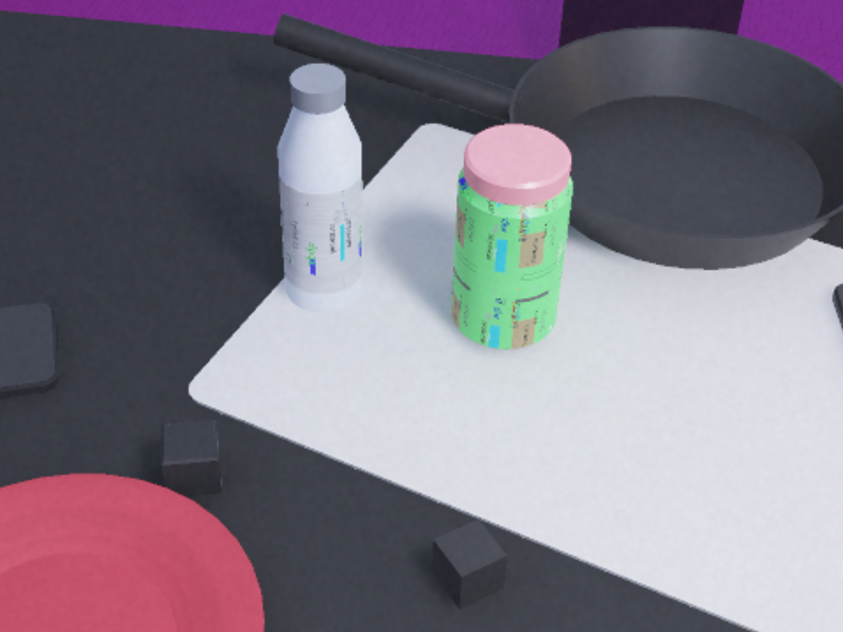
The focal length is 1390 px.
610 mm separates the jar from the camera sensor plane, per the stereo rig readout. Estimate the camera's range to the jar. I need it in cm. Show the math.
Distance from the camera ≈ 61.0 cm (as stated)
Answer: 61.0 cm
